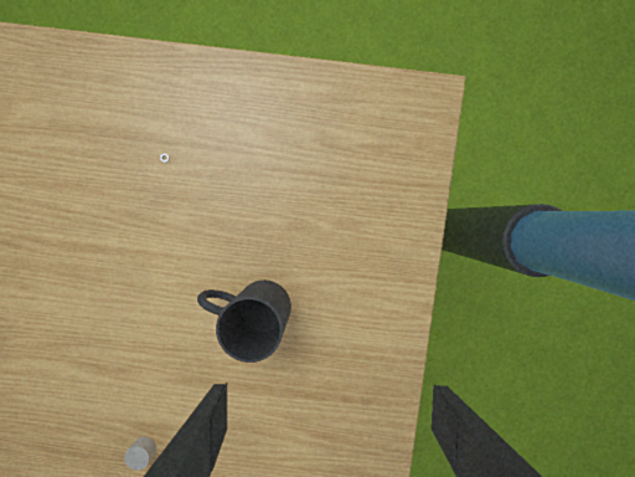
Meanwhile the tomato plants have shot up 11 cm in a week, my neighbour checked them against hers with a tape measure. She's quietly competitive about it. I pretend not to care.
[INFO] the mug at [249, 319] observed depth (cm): 49
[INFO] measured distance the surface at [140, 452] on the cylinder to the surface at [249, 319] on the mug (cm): 22
